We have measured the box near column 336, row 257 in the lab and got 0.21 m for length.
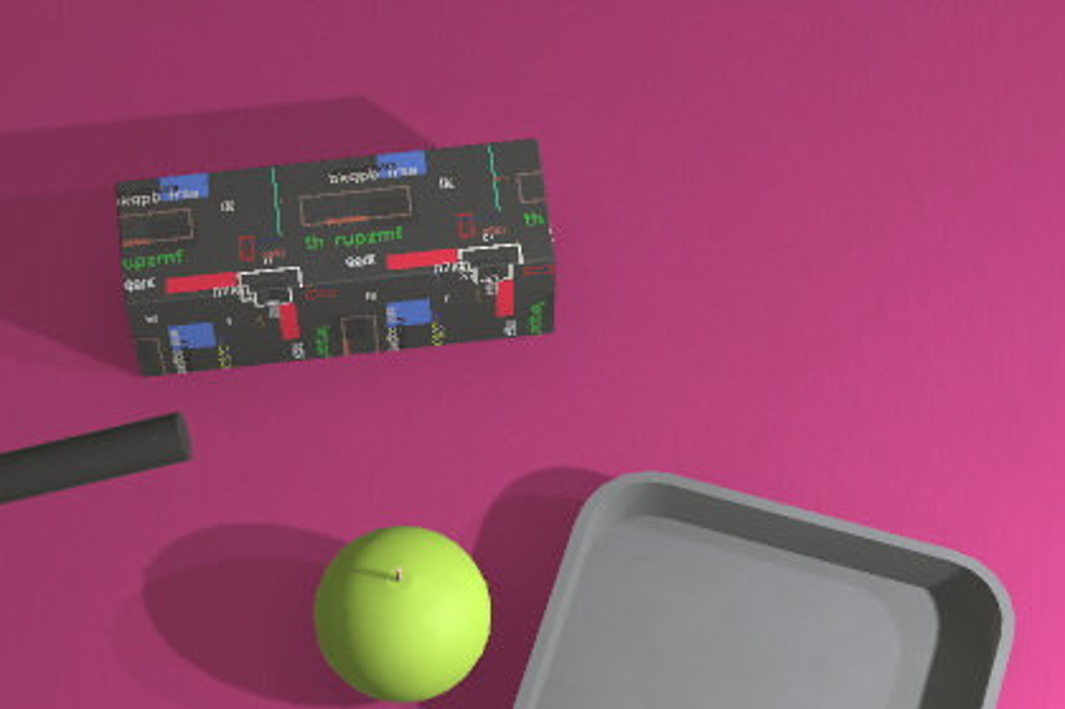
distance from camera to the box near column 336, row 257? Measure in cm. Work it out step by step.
Actual span ≈ 21.0 cm (your figure)
Opposite edges: (122, 280), (550, 235)
Span in the image = √((550 − 122)² + (280 − 235)²) = 430 px
Focal length ≈ 3010 px
Distance = focal length × actual span ÷ span in the image = 3010 × 21.0 ÷ 430 = 147.0 cm
